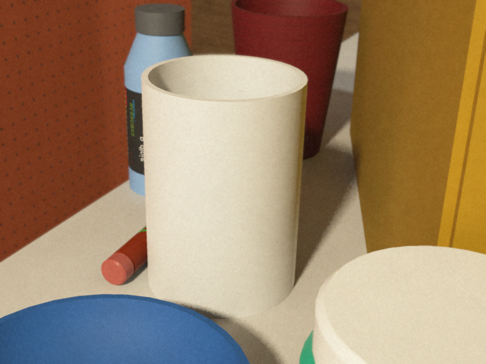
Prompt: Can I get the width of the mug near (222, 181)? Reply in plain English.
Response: It measures about 2.9 inches.

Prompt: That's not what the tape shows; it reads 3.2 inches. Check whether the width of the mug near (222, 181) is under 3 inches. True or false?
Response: False.

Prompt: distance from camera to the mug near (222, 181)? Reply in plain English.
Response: It's 13.5 inches away.

